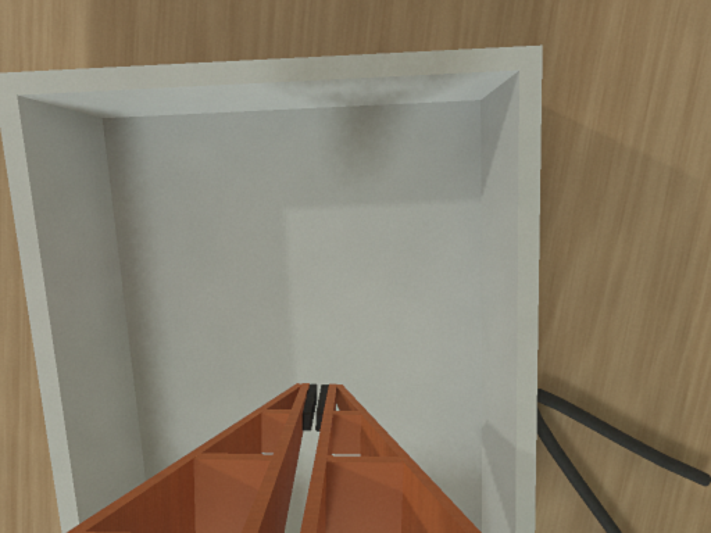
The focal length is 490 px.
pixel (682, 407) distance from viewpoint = 19.5 centimeters
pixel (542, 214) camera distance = 18.4 centimeters
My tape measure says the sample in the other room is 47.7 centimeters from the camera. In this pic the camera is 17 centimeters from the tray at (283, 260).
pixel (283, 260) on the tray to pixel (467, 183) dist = 6.8 centimeters
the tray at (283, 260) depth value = 17 centimeters
